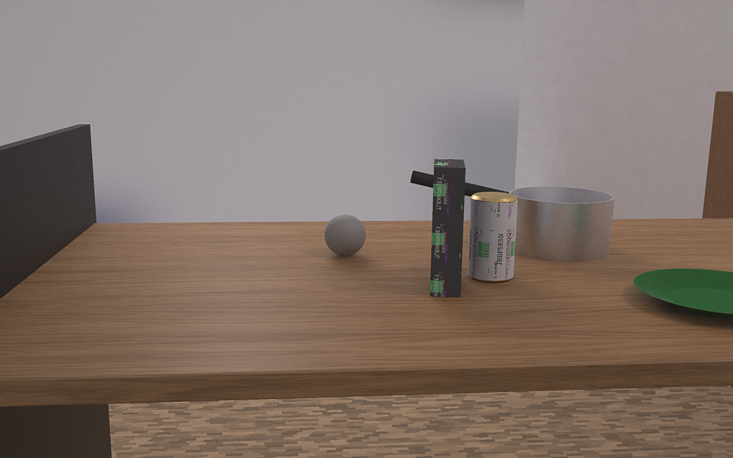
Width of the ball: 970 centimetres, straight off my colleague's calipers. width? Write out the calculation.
970 centimetres can't be right, so I'll go by the picture.
Distance from the camera ~ 119.6 cm
Edge pixels: (324, 235), (365, 235)
Apparent span = 365 - 324 = 41 px
Focal length ~ 760 px
True span = distance from the camera * apparent span / focal length = 119.6 * 41 / 760 = 6.5 cm
